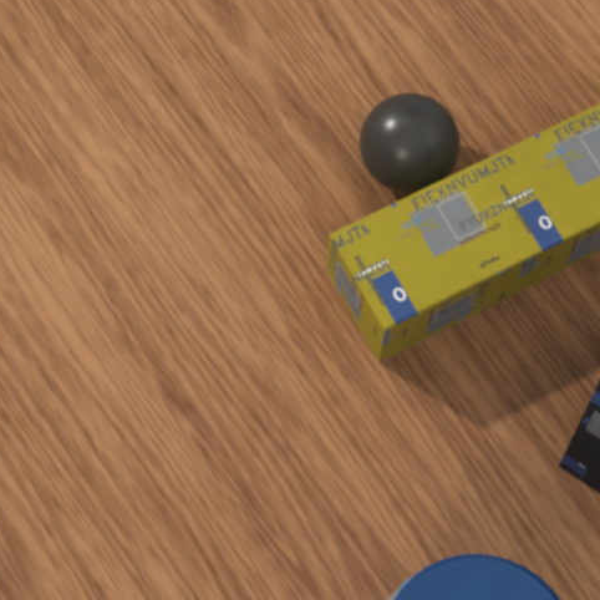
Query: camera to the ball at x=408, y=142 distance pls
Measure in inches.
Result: 33.8 inches.
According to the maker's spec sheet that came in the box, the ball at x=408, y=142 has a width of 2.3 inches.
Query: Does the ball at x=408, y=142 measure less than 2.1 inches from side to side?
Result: No.
